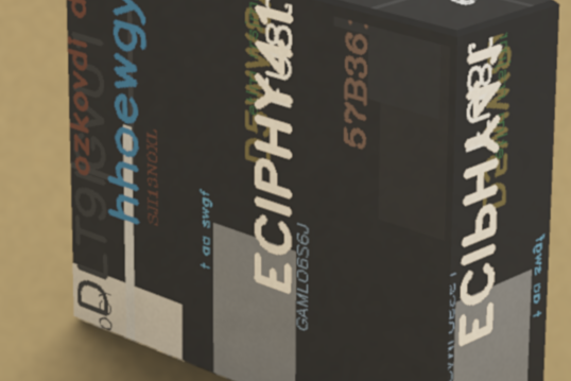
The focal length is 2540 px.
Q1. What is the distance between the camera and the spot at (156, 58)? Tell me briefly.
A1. The depth of the spot at (156, 58) is 447 mm.

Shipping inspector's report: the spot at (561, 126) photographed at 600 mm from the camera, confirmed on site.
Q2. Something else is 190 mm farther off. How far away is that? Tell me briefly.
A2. That comes to 790 mm.

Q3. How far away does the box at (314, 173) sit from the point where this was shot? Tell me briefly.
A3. In camera coordinates, the box at (314, 173) has a depth of 434 mm.

